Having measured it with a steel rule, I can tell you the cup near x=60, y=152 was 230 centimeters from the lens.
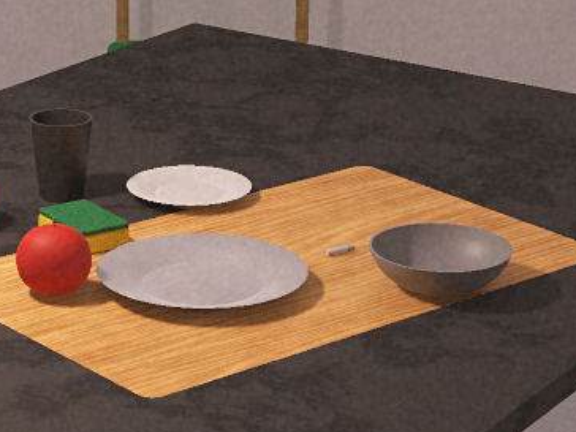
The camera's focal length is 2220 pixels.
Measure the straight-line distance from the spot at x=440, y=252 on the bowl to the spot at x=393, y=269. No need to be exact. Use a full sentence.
The spot at x=440, y=252 on the bowl and the spot at x=393, y=269 are 11 centimeters apart.
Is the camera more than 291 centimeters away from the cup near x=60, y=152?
no
